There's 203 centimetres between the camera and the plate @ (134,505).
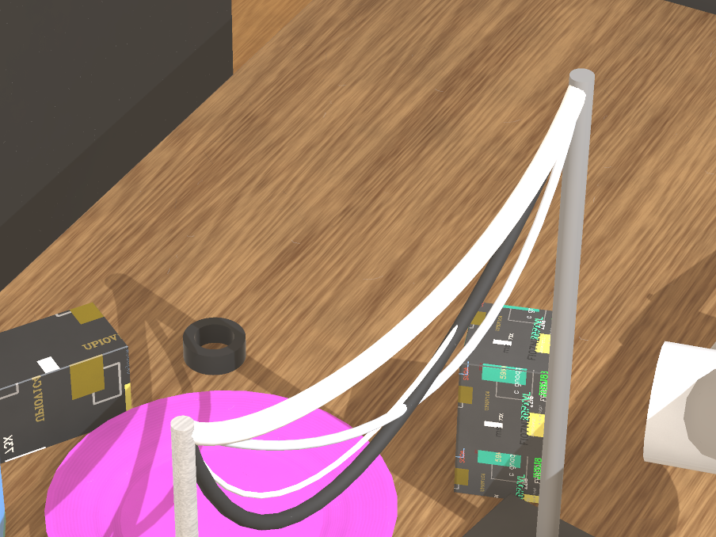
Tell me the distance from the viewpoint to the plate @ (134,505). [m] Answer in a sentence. The depth of the plate @ (134,505) is 2.03 m.
